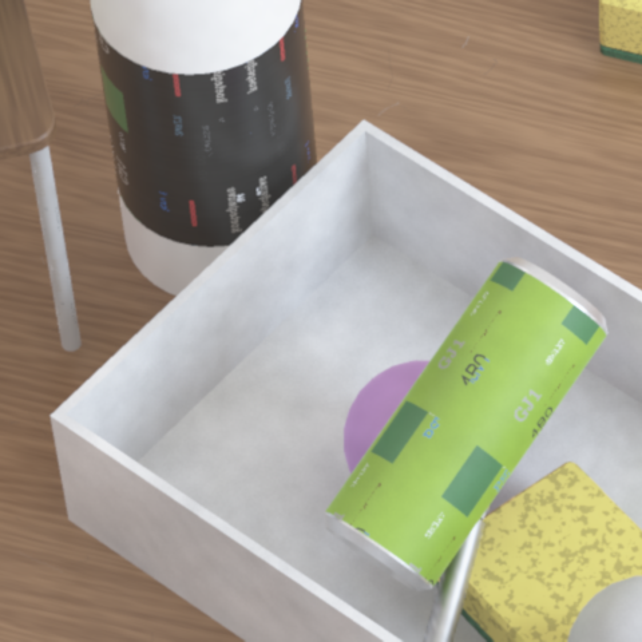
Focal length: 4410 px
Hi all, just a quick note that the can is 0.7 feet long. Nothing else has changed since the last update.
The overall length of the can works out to 0.7 feet.
